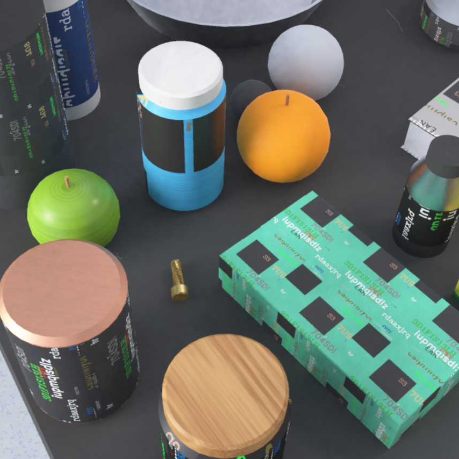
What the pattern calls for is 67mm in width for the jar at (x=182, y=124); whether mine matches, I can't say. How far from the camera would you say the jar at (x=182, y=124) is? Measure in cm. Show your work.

Physical size ~ 6.1 cm
Endpoints: (140, 125), (224, 125)
Size in the image = 224 - 140 = 84 px
Focal length ~ 780 px
Distance = focal length * physical size / size in the image = 780 * 6.1 / 84 = 56.6 cm
